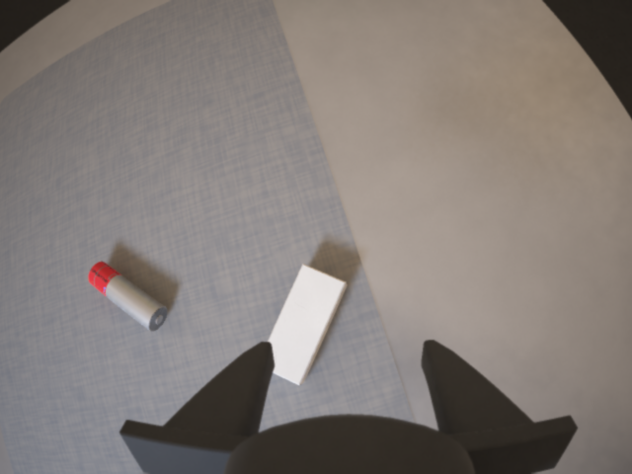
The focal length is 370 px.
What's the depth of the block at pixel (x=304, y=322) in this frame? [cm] 22.4 centimeters
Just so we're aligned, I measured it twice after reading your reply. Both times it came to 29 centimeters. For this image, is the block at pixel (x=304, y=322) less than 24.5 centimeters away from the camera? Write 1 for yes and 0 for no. 0
